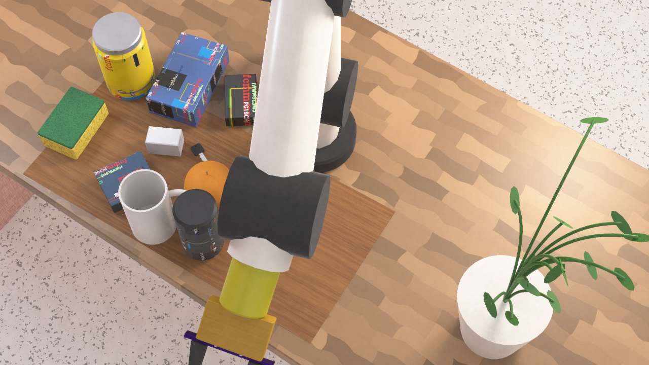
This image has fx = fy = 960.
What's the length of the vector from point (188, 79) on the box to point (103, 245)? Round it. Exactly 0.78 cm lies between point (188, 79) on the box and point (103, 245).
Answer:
About 0.78 m, going by the photo. Is 0.78 cm a typo?
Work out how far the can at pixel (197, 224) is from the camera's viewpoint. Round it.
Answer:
about 1.41 m
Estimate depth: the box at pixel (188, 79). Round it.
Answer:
about 1.62 m
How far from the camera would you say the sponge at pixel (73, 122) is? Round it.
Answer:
about 1.59 m
